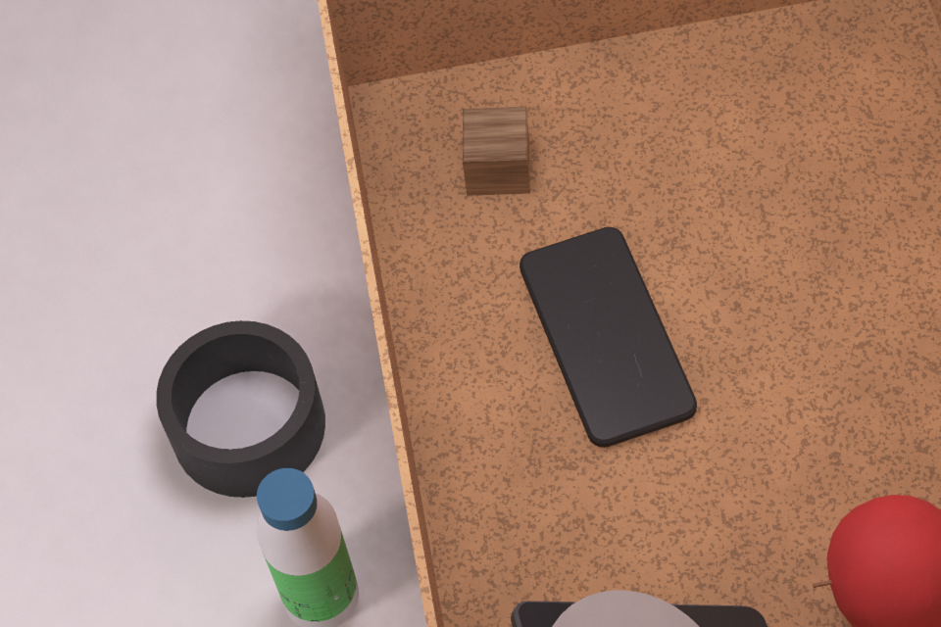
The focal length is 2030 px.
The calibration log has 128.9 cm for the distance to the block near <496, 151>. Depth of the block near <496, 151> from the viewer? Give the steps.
Depth = 128.9 cm (as stated)
So the depth is 128.9 cm.
